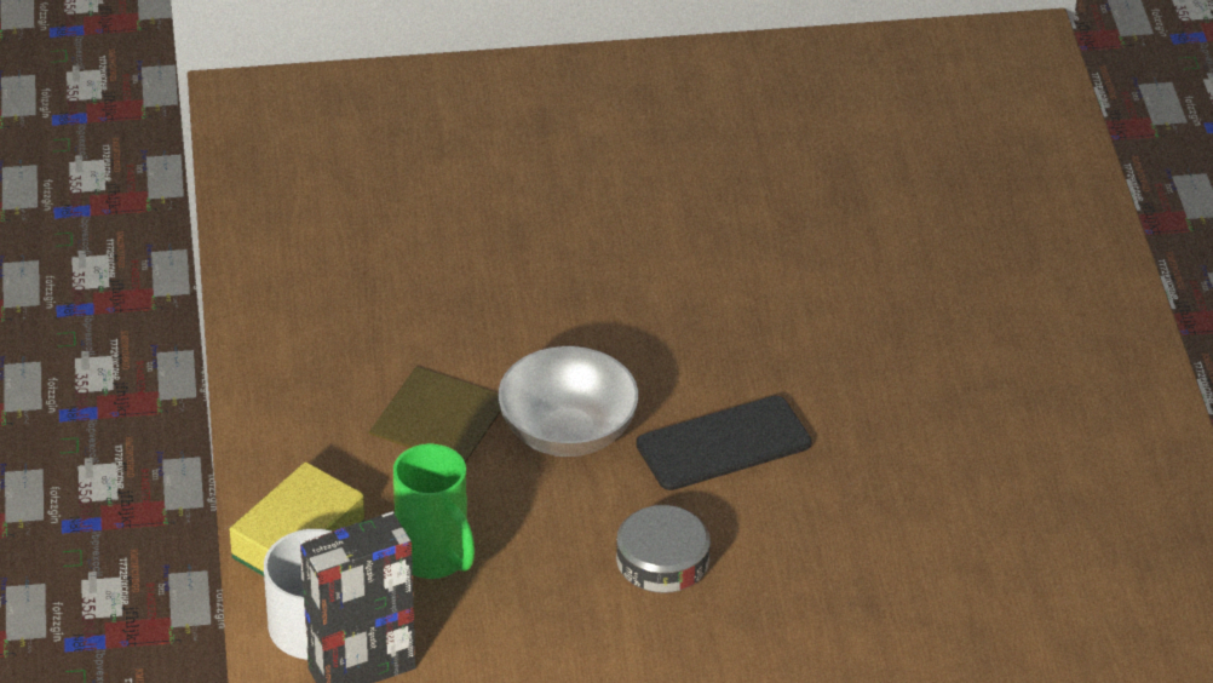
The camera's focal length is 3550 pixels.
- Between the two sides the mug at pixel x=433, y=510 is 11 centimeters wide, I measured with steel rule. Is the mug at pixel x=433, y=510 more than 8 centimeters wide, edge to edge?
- yes
